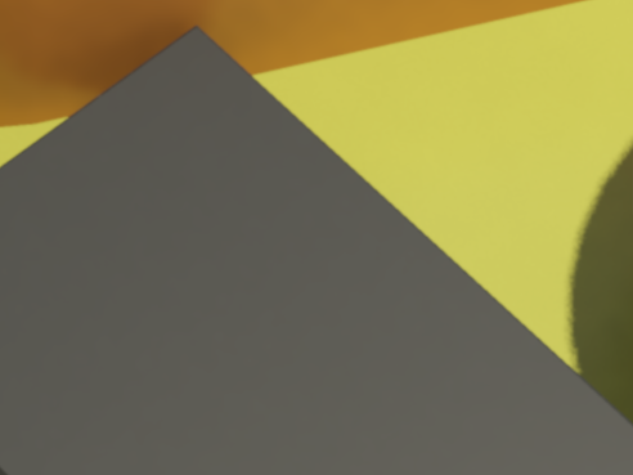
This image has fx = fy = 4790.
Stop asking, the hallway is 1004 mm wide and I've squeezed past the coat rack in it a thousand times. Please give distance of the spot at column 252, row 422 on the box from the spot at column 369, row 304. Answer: ~32 mm
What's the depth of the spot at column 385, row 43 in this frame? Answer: 898 mm from the camera.
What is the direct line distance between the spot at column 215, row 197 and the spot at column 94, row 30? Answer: I'd say 41 mm.
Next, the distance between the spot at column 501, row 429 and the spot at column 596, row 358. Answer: The distance is about 43 mm.
